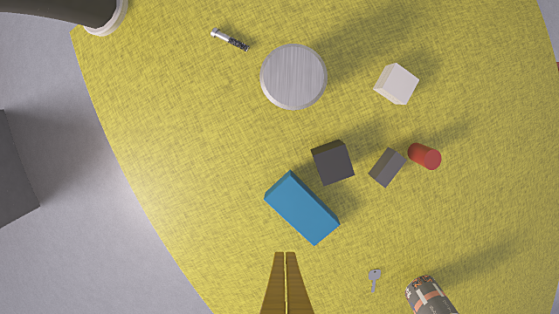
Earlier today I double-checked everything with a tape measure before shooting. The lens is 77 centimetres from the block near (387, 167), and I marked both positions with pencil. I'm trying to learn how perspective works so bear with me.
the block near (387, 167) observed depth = 77 centimetres
